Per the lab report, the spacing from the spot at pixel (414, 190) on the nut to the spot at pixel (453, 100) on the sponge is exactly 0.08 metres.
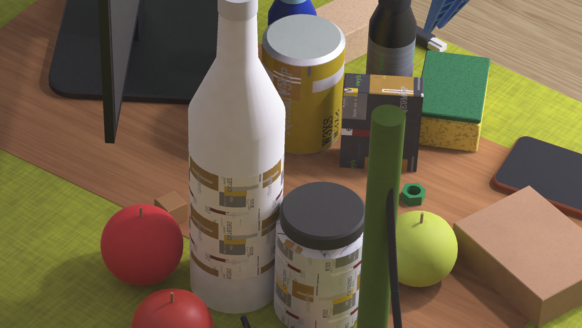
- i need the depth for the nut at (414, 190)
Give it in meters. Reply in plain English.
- The z-distance from the camera to the nut at (414, 190) is 1.36 metres.
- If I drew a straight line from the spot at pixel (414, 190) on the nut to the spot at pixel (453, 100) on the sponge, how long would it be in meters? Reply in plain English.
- Between the spot at pixel (414, 190) on the nut and the spot at pixel (453, 100) on the sponge, the distance is 0.08 metres.
